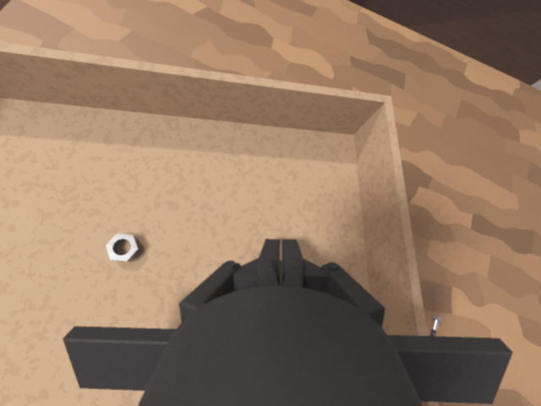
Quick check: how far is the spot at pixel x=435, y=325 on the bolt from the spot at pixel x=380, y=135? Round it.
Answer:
0.12 meters
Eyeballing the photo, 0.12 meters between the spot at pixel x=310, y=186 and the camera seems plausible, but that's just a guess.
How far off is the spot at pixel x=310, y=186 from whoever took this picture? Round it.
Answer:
0.17 meters
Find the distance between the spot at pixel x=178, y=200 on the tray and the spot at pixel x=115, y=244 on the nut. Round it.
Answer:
0.04 meters
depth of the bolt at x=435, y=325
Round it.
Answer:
0.16 meters
